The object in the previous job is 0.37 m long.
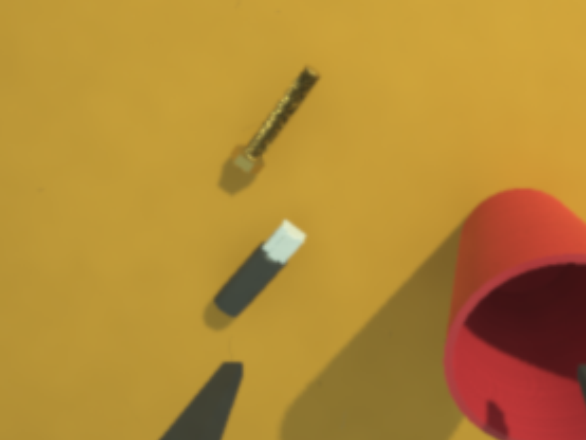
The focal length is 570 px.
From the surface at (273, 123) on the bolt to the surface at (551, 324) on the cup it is 0.14 m.
